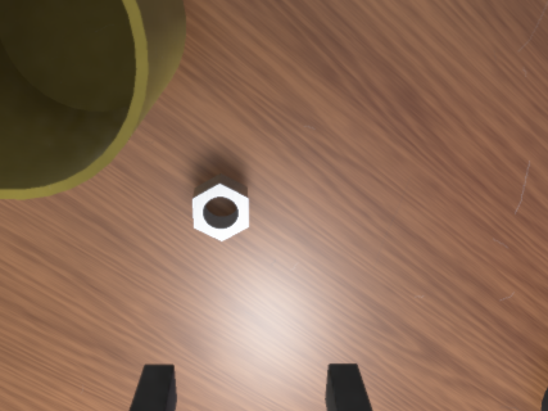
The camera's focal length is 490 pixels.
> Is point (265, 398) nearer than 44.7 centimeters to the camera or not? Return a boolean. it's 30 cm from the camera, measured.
true
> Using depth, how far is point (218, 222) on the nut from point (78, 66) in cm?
9.4 centimeters
